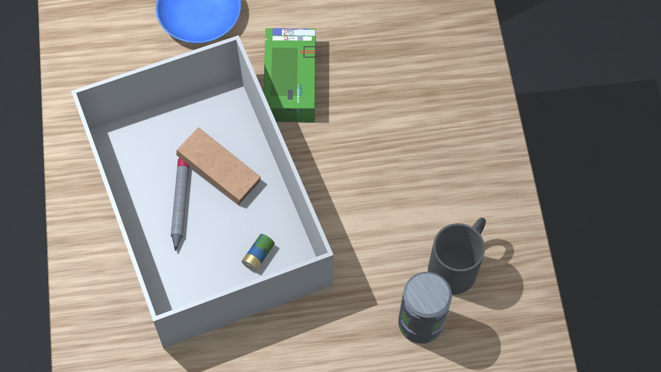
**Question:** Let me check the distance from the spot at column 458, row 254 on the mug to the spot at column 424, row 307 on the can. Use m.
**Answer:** 0.18 metres

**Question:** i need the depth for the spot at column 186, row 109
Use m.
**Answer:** 1.91 metres

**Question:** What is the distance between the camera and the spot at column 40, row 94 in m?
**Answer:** 2.71 metres

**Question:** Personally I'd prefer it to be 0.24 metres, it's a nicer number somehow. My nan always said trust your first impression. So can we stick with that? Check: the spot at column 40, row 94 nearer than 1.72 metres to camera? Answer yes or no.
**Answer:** no

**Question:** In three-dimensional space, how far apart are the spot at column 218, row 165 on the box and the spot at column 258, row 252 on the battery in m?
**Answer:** 0.15 metres

